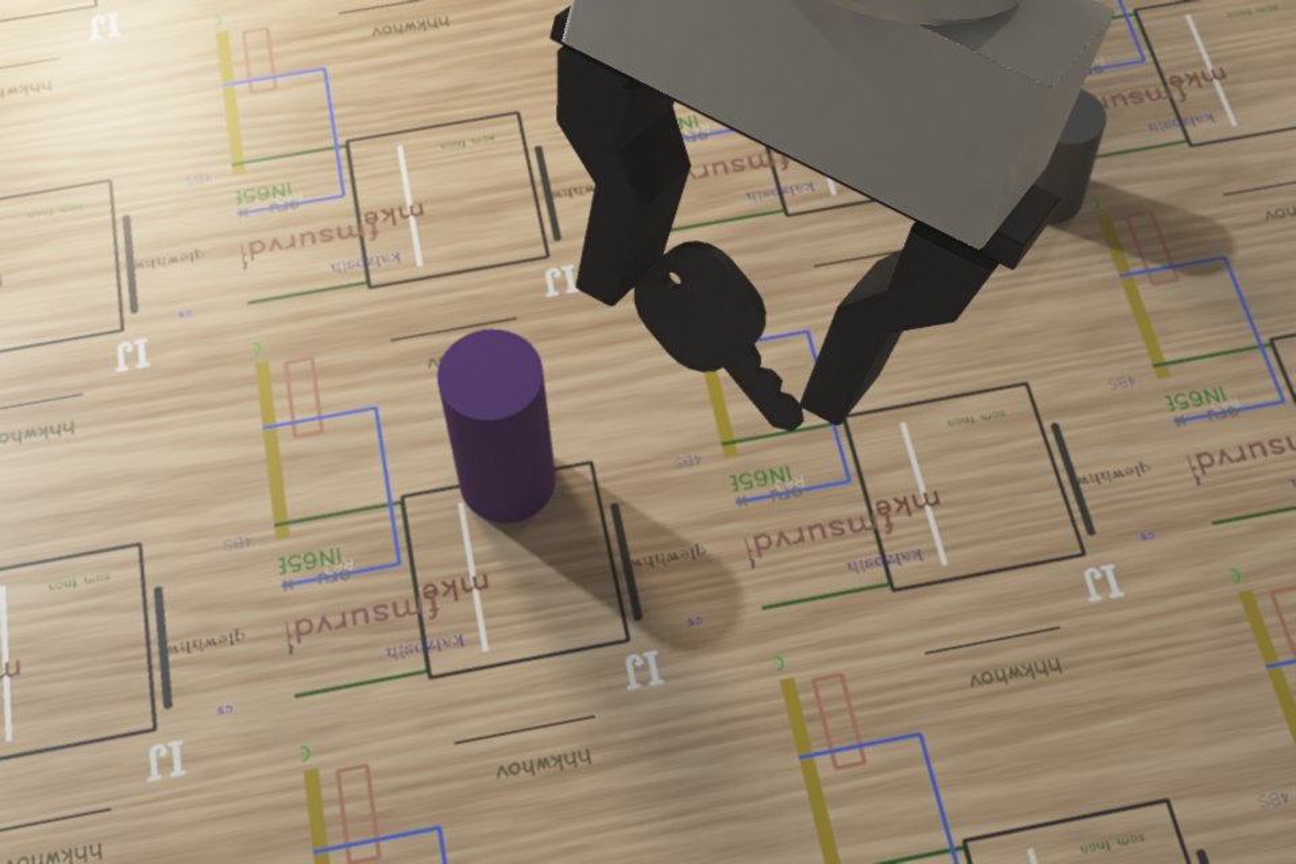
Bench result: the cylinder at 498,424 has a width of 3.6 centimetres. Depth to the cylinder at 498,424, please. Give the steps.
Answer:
Real size ~ 3.6 cm (given)
Edges: (448, 433), (549, 418)
Size in pixels = sqrt((549 - 448)**2 + (433 - 418)**2) = 102 px
Focal length ~ 2020 px
Distance from the camera = focal length * real size / size in pixels = 2020 * 3.6 / 102 = 71.3 cm
